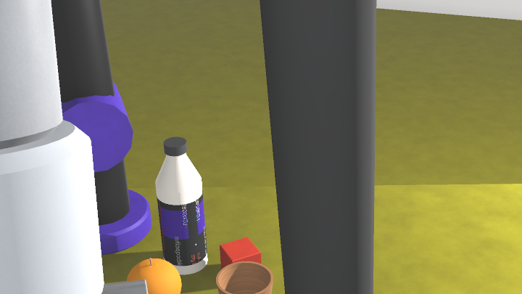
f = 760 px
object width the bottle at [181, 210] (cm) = 6
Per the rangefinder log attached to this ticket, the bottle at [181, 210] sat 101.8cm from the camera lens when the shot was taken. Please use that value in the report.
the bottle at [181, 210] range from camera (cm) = 101.8
